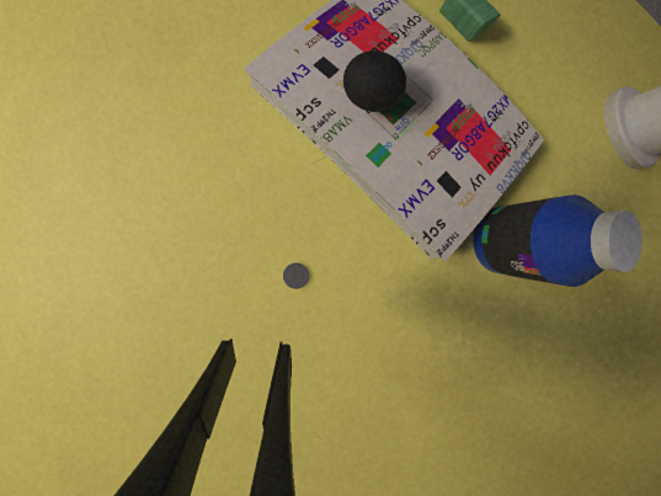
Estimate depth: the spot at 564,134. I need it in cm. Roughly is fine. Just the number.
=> 25
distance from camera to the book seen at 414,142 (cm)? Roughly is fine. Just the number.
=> 22
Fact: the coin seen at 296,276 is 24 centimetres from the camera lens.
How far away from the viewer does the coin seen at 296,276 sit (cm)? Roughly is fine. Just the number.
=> 24
